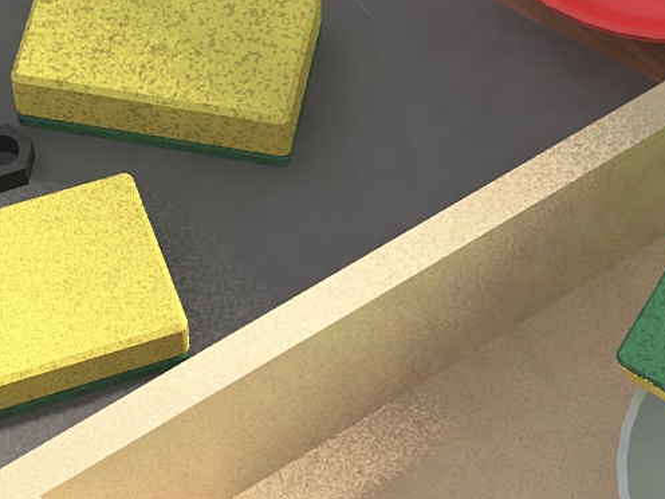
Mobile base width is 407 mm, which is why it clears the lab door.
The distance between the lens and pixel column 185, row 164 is 969 mm.
